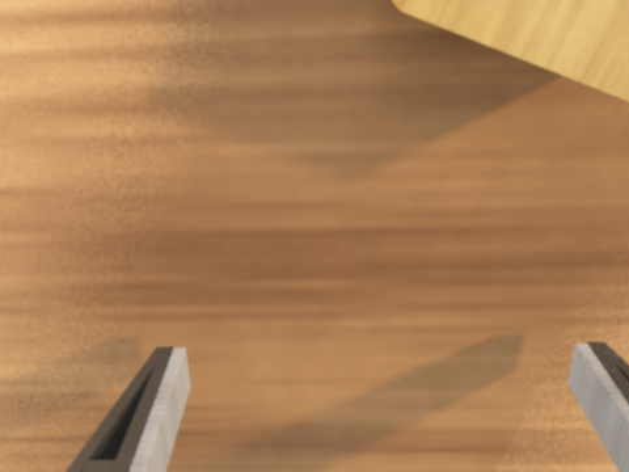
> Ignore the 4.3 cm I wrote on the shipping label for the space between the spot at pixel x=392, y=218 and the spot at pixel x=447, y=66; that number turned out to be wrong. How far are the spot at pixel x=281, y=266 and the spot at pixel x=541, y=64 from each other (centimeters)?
6.4 cm
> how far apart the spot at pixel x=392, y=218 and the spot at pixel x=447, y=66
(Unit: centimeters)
2.8 cm
